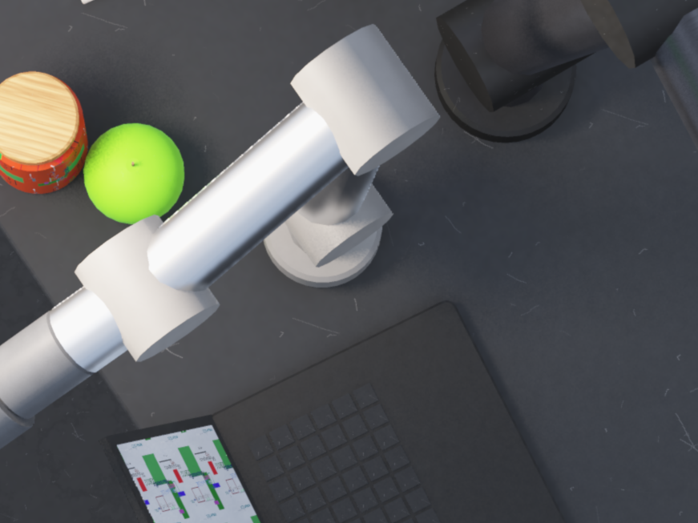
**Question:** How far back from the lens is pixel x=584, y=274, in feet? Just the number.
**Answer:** 11.6

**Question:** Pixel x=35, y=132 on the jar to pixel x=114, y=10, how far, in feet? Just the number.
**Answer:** 0.6

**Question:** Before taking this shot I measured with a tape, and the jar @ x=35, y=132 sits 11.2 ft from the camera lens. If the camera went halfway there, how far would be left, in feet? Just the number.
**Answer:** 5.6

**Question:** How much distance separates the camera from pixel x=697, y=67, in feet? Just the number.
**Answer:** 9.1

